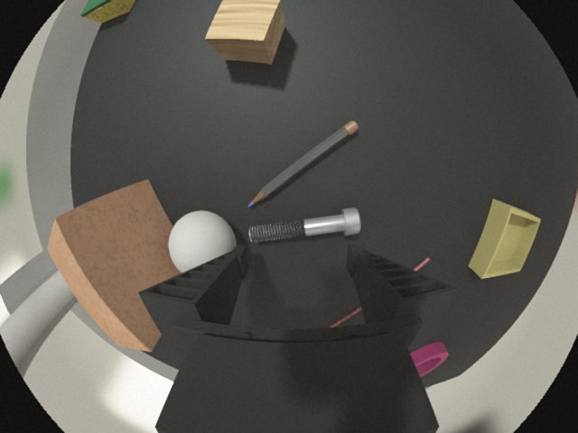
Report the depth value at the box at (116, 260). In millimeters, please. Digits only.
84

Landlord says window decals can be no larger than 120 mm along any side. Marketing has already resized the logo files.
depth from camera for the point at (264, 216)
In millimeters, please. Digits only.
142

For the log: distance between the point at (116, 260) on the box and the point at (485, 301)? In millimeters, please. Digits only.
459

